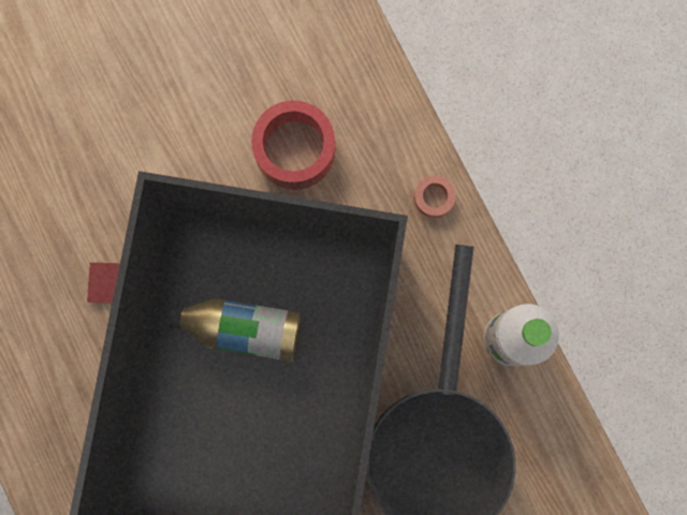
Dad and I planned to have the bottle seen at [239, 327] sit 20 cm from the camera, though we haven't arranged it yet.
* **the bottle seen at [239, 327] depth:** 112.6 cm
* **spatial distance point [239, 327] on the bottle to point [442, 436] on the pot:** 28.4 cm
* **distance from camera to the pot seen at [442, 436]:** 116.9 cm
